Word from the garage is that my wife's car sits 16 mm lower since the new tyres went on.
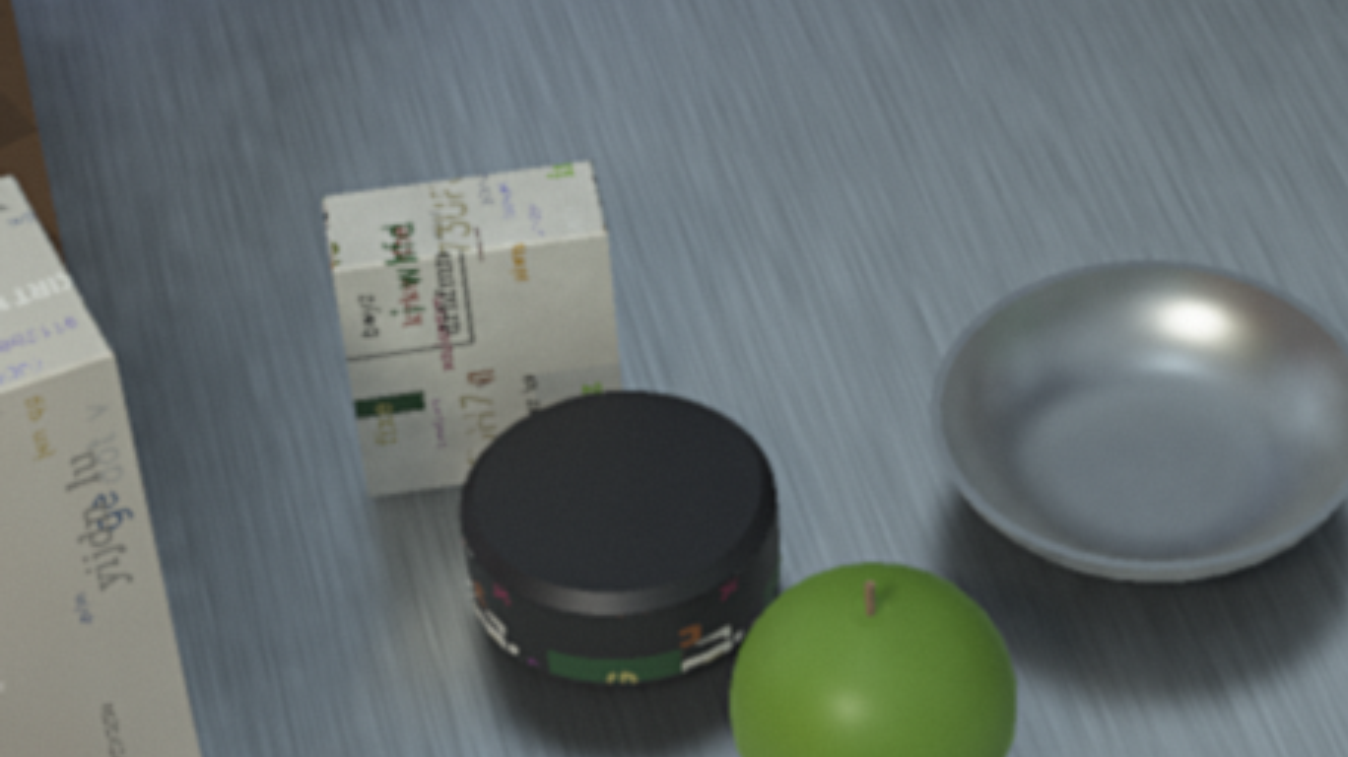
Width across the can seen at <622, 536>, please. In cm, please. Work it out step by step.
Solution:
Distance from the camera ≈ 108.4 cm
Edges: (462, 536), (778, 536)
Size in the image = 778 - 462 = 316 px
Focal length ≈ 4090 px
Real size = distance from the camera × size in the image / focal length = 108.4 × 316 / 4090 = 8.4 cm
